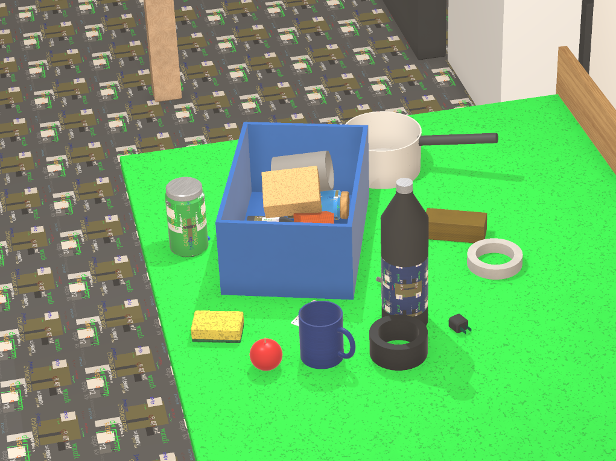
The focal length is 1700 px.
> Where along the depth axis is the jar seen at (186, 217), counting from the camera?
3.37 m
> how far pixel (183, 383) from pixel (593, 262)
0.87 m
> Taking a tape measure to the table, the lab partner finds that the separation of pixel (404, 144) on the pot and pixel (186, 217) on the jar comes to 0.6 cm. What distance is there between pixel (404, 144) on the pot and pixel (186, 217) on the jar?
Roughly 0.6 m. The 0.6 cm figure must have the wrong number or unit.
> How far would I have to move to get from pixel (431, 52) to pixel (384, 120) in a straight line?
1.83 m
